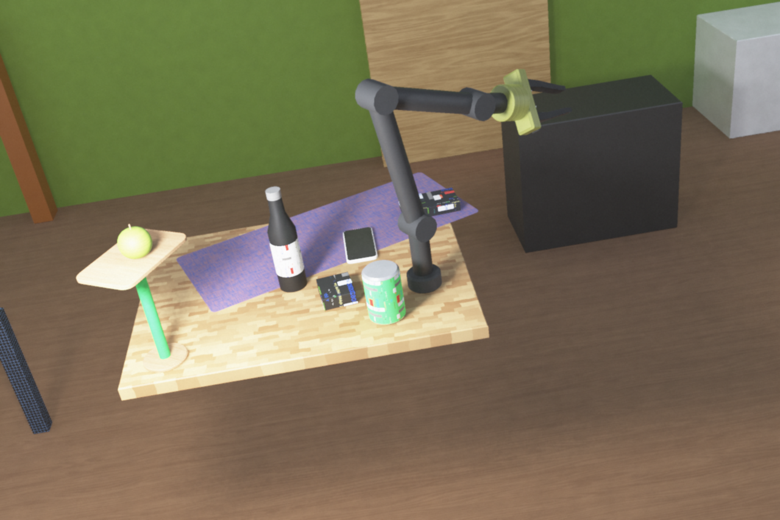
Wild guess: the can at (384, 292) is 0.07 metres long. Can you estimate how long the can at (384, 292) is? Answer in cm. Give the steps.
Distance from the camera ≈ 172.9 cm
Edges: (378, 261), (389, 324)
Size in pixels = √((389 − 378)² + (324 − 261)²) = 64 px
Focal length ≈ 890 px
True size = distance from the camera × size in pixels / focal length = 172.9 × 64 / 890 = 12.4 cm
